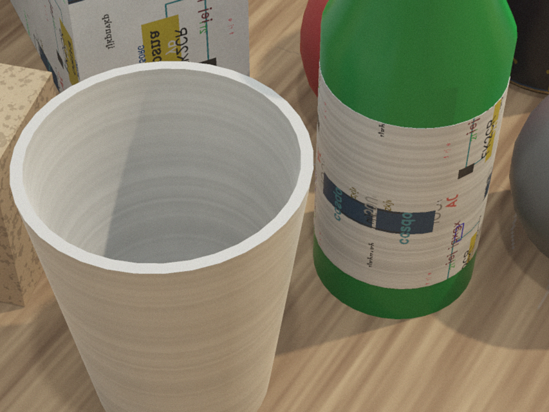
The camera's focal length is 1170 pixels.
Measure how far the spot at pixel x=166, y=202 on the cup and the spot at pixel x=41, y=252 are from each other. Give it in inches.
2.6
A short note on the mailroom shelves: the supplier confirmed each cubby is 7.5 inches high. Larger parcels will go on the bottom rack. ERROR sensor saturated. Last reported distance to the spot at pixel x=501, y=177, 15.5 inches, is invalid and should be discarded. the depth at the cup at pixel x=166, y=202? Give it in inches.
13.4
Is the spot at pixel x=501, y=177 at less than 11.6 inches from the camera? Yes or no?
No
